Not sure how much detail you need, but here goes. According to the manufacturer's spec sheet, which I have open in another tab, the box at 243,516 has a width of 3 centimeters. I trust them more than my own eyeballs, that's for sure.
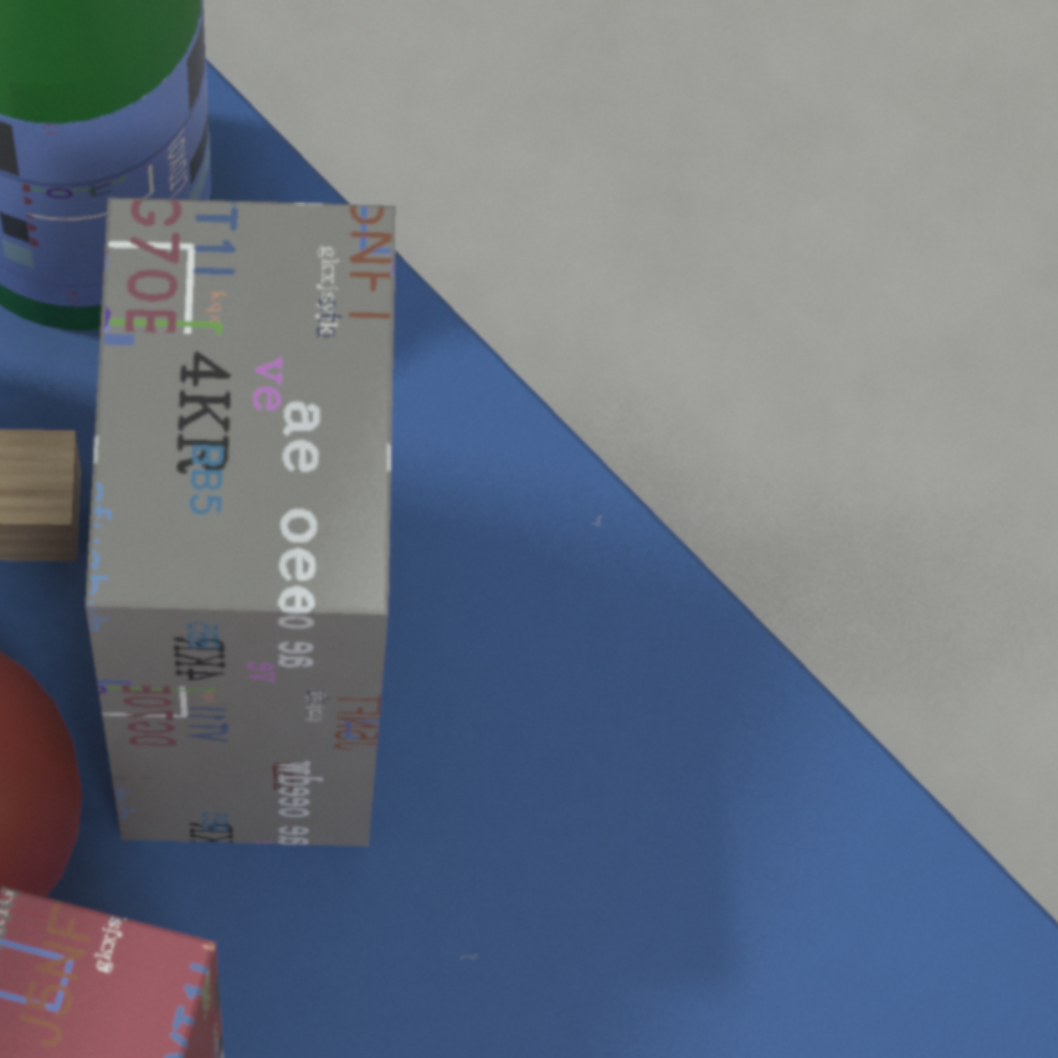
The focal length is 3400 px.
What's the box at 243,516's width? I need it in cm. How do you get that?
True span = 3.0 cm (given)
There's nothing to calculate: the width is 3.0 cm.
